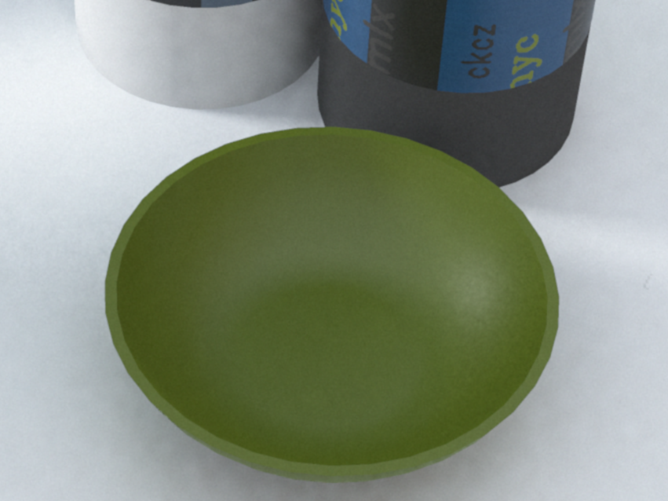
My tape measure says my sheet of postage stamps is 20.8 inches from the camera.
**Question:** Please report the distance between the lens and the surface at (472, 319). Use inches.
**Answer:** 23 inches

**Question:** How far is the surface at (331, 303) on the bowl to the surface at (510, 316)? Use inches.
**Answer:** 2 inches

